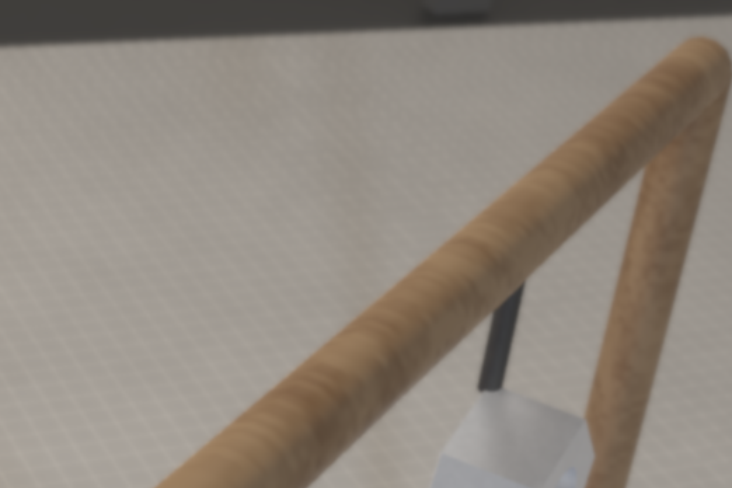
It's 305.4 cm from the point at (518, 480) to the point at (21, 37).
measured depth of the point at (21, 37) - 328.7 cm
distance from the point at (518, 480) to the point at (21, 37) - 305.4 cm
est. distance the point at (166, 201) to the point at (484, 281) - 61.8 cm
